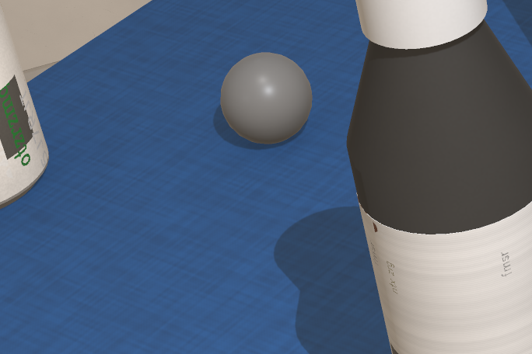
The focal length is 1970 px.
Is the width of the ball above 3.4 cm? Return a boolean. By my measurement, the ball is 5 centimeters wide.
true
